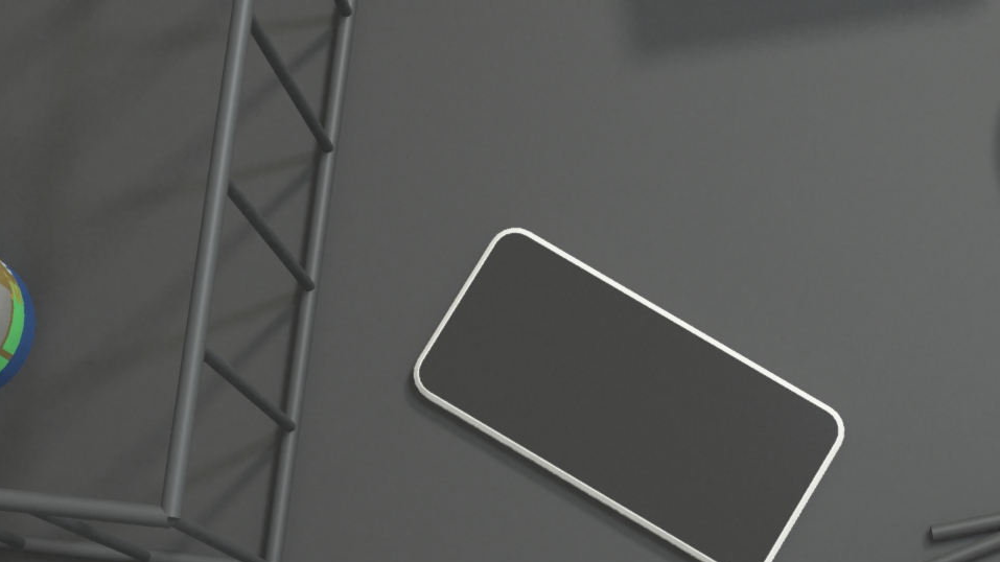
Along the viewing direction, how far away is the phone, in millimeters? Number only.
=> 900
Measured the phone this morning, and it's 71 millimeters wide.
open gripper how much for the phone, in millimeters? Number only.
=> 71
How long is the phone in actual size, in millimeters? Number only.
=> 148
